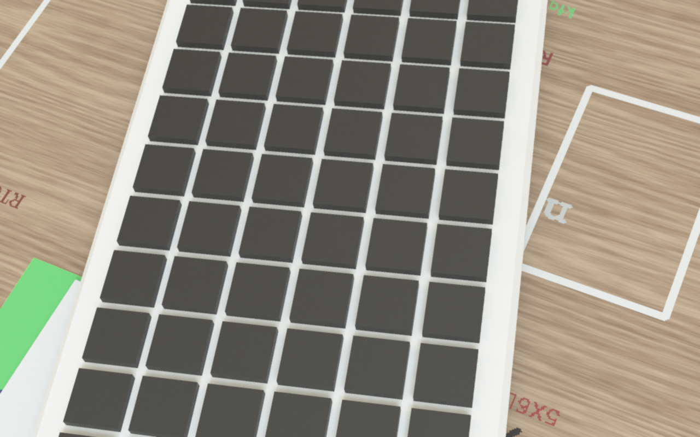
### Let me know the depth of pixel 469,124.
about 33.8 cm

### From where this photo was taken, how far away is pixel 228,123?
about 34.7 cm

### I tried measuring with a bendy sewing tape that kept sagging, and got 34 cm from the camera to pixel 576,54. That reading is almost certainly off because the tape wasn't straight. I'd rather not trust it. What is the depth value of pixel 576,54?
about 37.1 cm

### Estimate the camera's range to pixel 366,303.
about 31.1 cm

